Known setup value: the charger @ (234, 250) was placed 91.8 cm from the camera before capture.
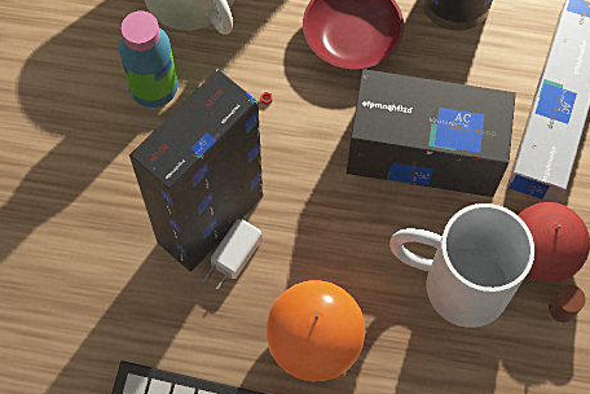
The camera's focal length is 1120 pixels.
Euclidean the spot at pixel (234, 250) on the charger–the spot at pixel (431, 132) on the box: 18.6 cm.
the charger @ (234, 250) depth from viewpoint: 91.8 cm.
